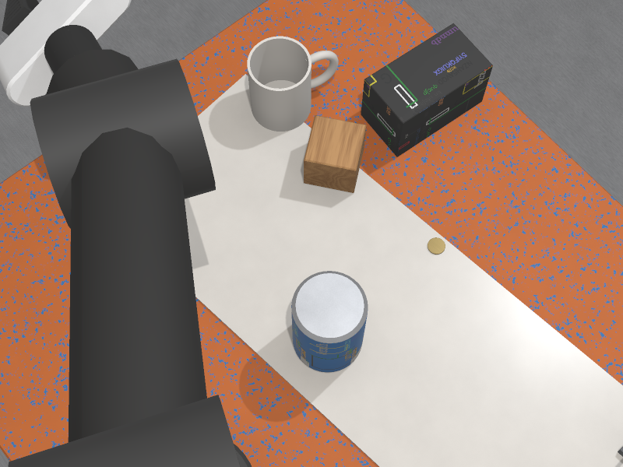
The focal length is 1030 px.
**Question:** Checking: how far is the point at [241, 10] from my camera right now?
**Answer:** It's 211.1 cm away.

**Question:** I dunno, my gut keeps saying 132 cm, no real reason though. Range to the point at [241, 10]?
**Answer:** It's about 211.1 cm away.

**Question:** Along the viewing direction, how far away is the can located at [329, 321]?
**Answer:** About 98.2 cm.

